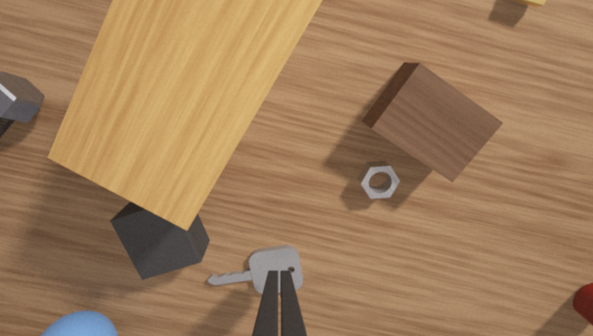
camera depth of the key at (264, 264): 17.8 centimeters.
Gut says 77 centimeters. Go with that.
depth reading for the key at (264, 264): 17.8 centimeters.
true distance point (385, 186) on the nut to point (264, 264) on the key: 7.5 centimeters.
